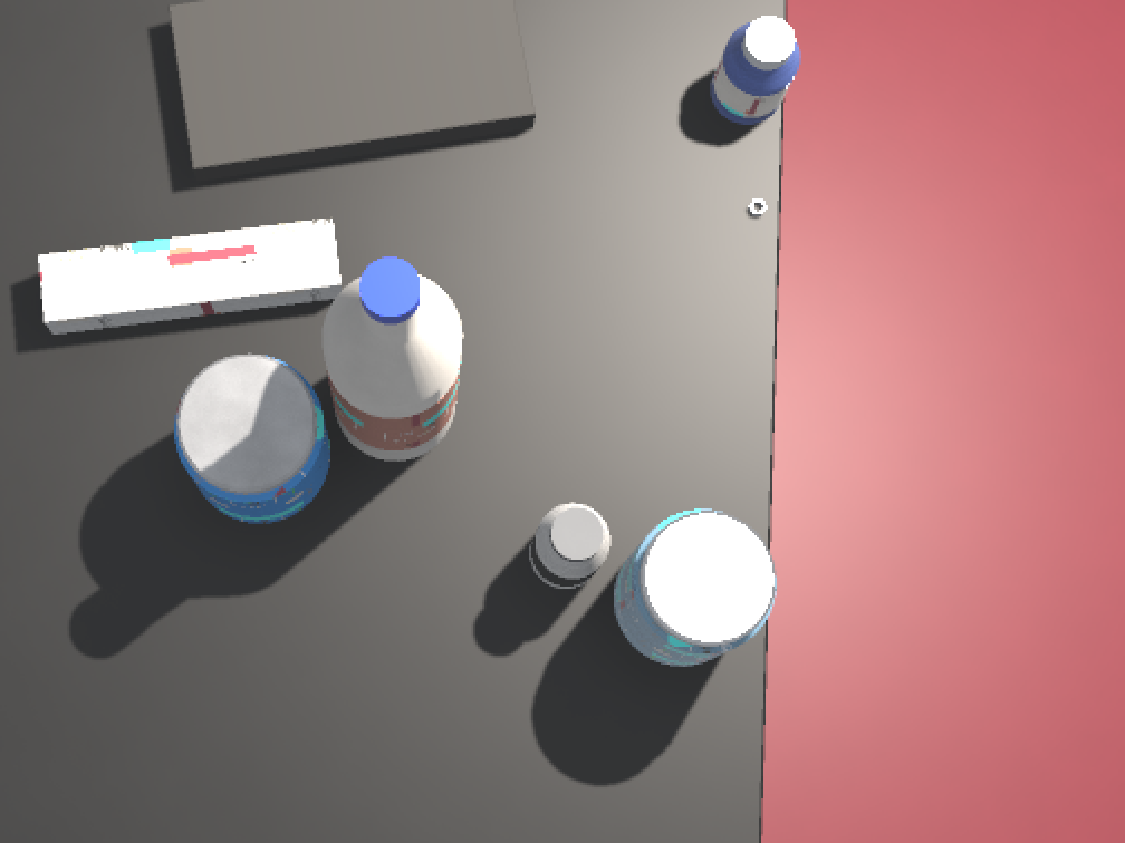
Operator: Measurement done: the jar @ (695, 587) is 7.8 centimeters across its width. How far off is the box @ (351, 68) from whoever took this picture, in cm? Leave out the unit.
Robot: 133.5
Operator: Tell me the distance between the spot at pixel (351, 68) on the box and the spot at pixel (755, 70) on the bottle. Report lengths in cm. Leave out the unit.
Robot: 25.3
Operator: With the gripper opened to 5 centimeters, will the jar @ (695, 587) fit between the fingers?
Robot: no
